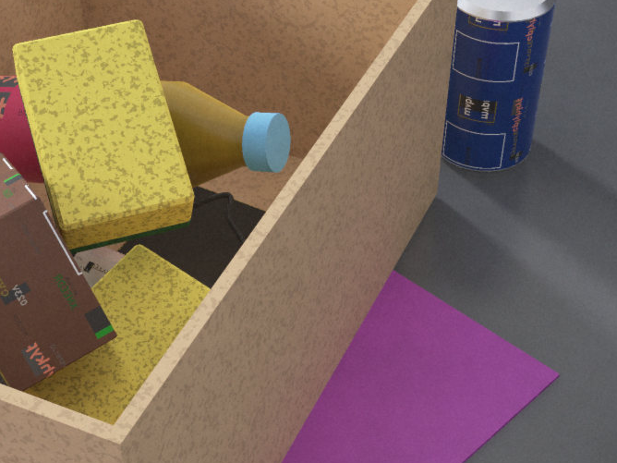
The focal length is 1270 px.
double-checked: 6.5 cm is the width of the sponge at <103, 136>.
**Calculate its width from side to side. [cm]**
6.5

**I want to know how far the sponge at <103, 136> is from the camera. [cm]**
59.4

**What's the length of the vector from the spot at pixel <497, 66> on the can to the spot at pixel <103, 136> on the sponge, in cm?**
29.2

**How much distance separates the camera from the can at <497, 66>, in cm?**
77.7

